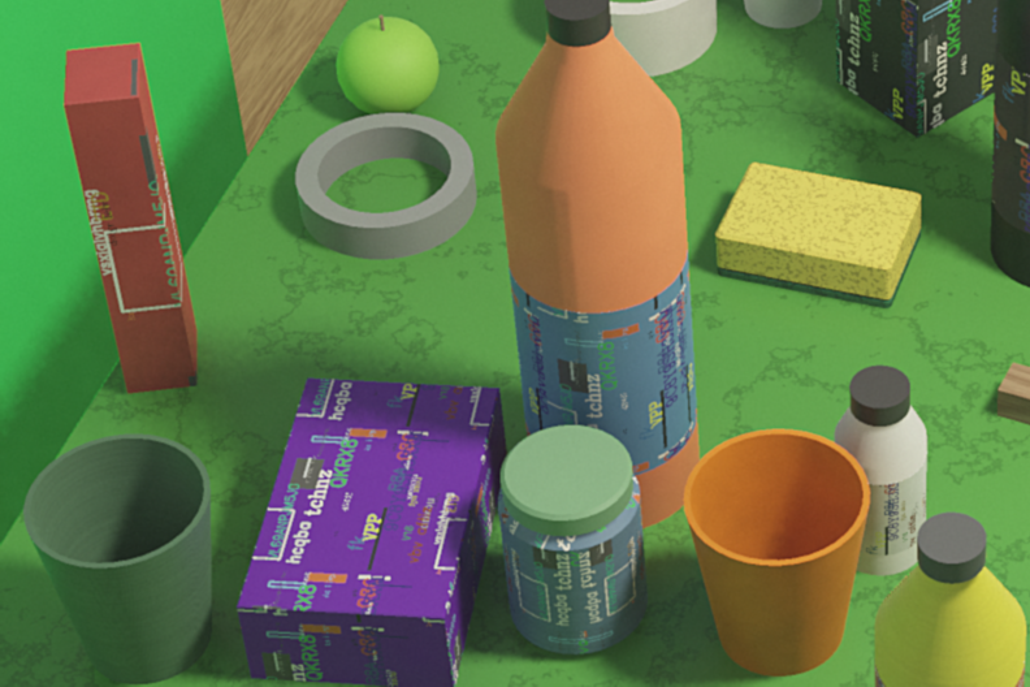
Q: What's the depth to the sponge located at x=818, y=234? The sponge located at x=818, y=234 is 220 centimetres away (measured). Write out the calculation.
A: Depth = 220.0 cm (as stated)
So the depth is 220.0 cm.
